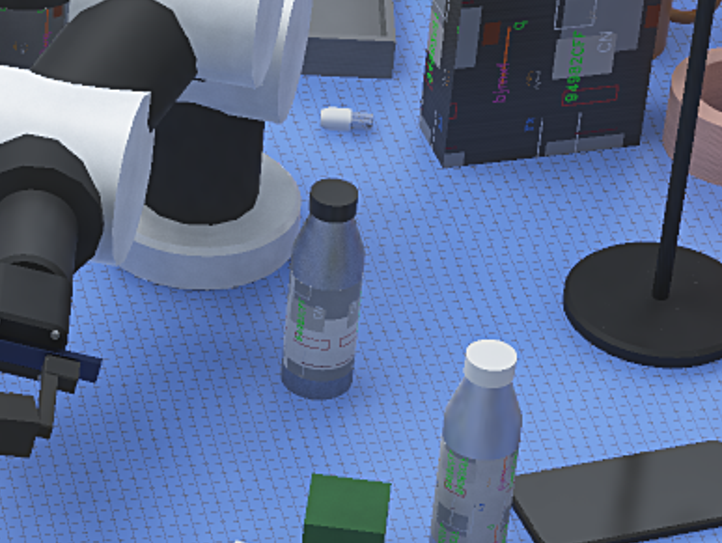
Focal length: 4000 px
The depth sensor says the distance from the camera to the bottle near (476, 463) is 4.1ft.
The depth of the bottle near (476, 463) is 4.1ft.
